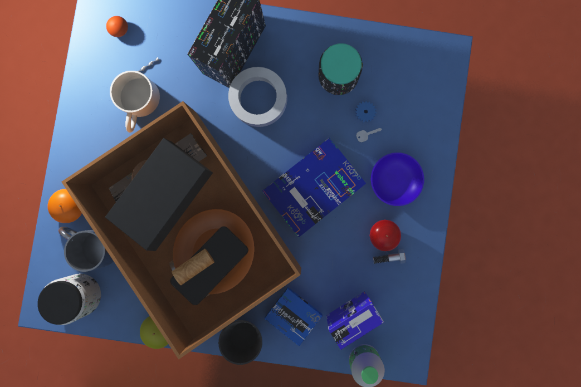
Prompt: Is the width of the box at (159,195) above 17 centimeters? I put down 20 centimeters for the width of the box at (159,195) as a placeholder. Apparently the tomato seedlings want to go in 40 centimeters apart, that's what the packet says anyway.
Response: no

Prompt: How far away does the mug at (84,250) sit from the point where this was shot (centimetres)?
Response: ~156 centimeters

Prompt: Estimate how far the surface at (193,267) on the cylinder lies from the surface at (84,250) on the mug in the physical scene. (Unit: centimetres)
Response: ~27 centimeters

